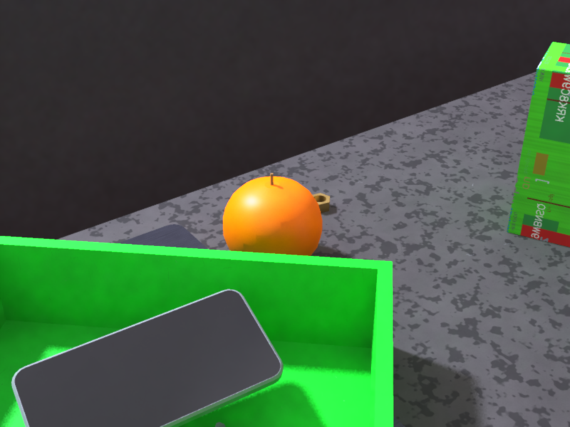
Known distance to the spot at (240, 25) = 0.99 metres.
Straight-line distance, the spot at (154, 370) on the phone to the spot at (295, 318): 0.12 metres.
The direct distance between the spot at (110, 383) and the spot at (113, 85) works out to 0.56 metres.
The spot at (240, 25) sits 0.99 metres from the camera.
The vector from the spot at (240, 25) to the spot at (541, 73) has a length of 0.51 metres.
